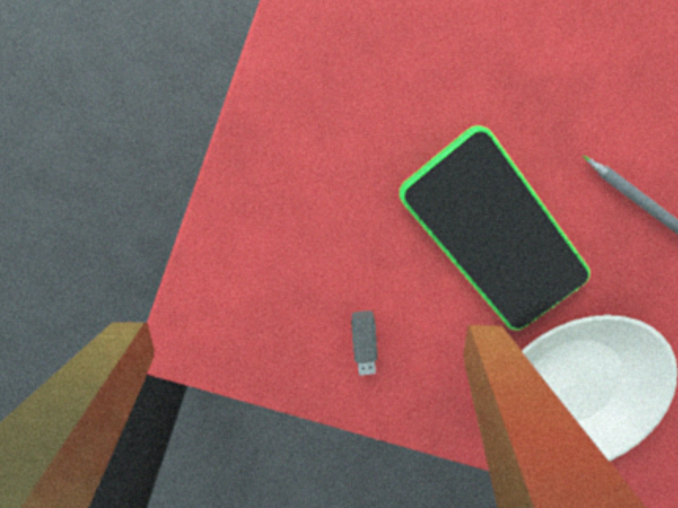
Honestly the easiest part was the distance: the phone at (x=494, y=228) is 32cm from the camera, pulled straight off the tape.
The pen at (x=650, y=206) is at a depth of 32.2cm.
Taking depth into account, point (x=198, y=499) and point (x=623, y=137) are 123.7cm apart.
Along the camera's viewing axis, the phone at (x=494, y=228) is 32cm out.
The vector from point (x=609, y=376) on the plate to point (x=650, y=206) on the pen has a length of 14cm.
